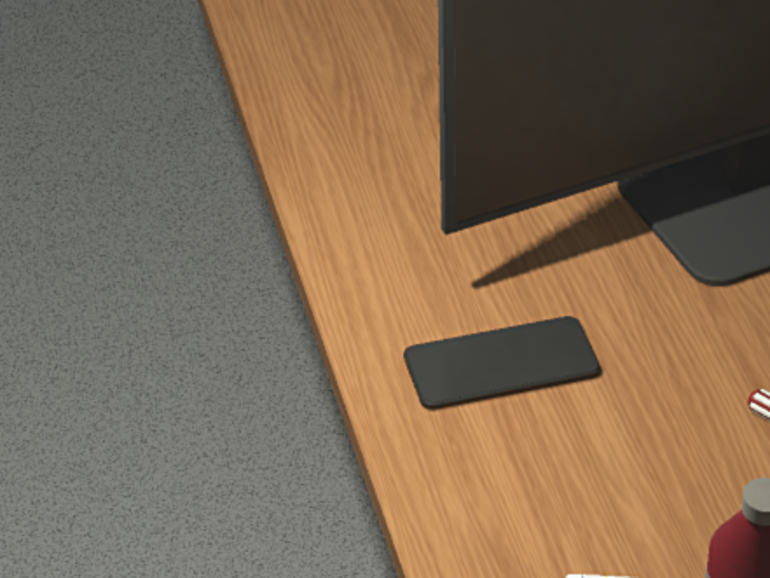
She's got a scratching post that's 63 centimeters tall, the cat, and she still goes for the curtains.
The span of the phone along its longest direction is 14 centimeters.
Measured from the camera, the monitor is 178 centimeters away.
